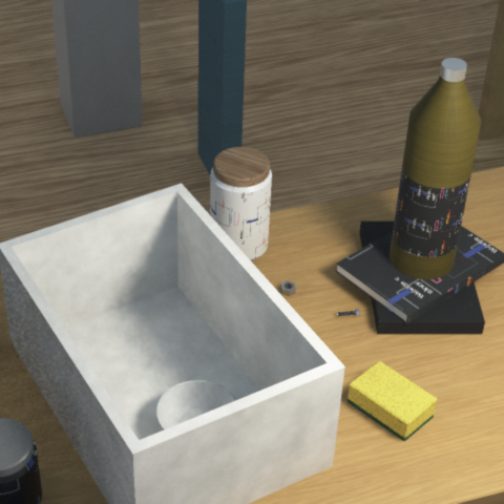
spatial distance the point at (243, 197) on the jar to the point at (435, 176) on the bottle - 0.26 meters
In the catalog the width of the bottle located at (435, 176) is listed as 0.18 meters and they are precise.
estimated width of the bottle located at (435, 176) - 0.18 meters
